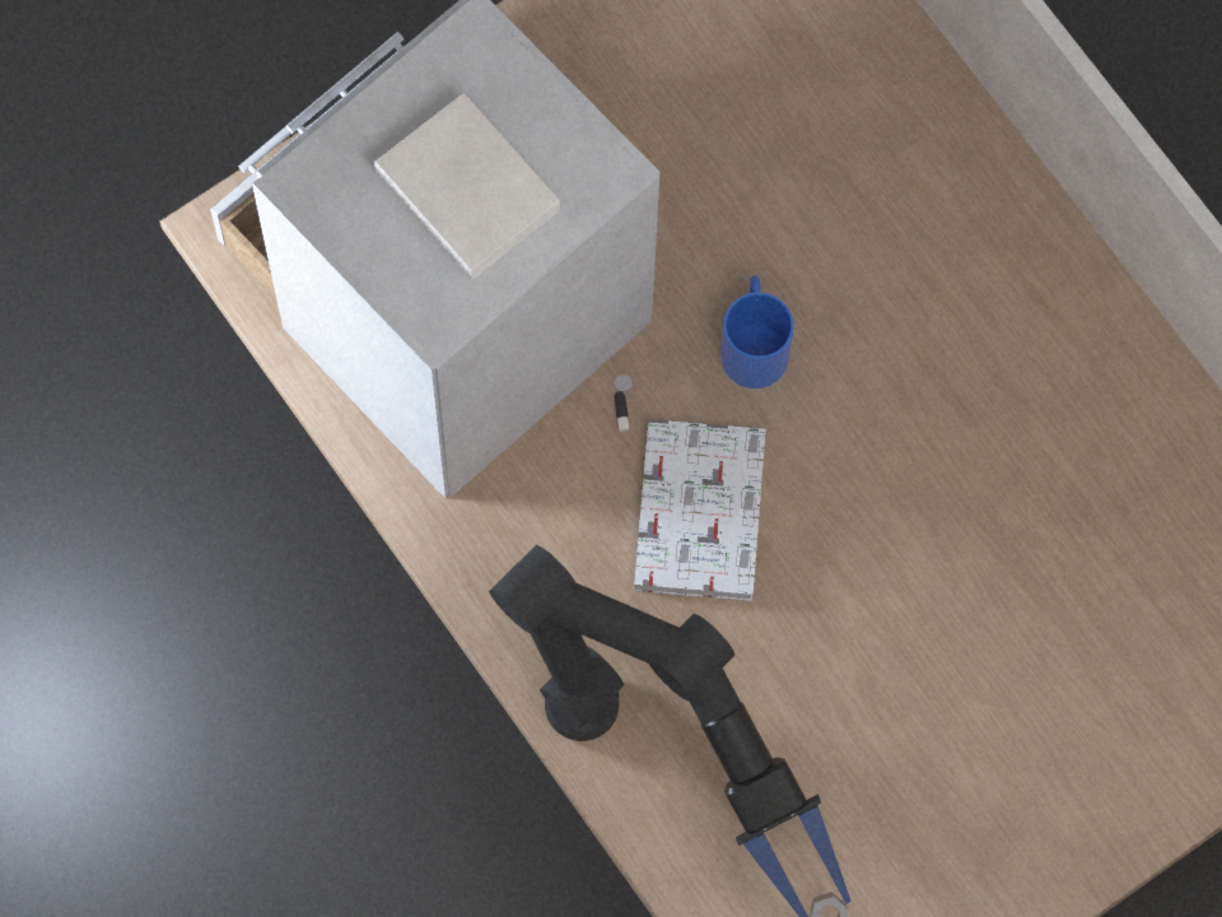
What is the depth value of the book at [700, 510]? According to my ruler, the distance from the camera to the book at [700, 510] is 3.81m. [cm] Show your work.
Depth ≈ 381.0 cm (as stated)
Answer: 381.0 cm
